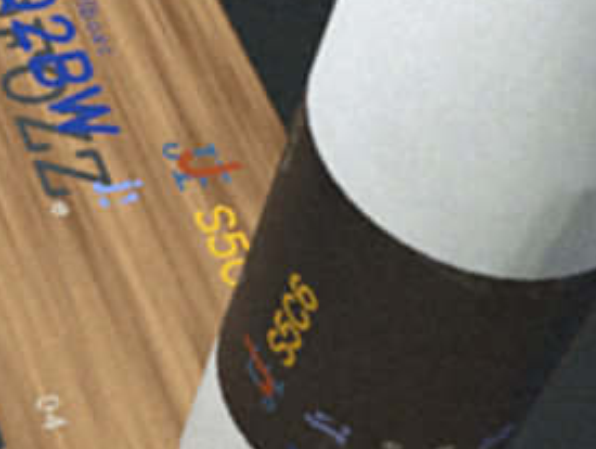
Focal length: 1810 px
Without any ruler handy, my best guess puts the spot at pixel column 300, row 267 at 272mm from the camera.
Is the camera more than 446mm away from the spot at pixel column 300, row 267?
No.
